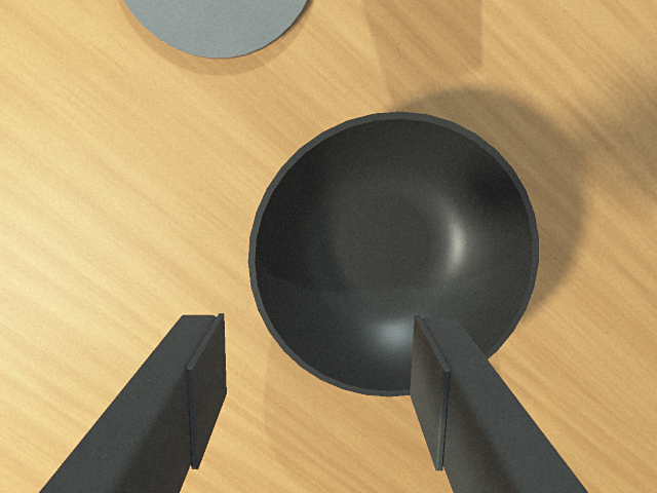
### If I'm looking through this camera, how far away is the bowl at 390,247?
25.5cm.

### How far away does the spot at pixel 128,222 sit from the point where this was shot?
25.3cm.

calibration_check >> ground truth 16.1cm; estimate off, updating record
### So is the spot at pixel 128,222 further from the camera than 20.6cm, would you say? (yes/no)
No.

